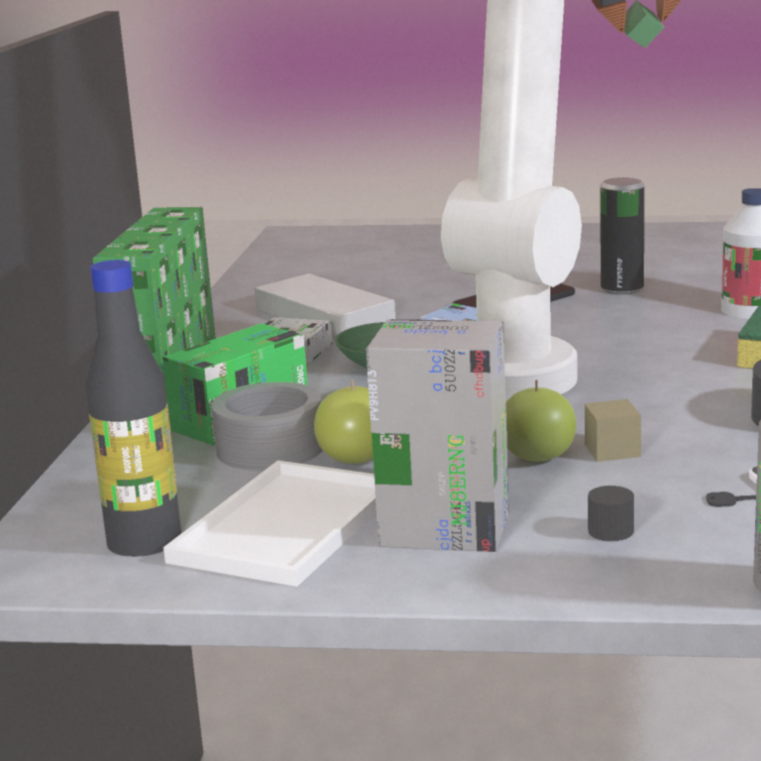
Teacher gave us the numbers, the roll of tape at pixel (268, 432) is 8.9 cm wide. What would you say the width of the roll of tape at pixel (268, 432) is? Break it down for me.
Physical span = 8.9 cm (your figure)
So the width is 8.9 cm.
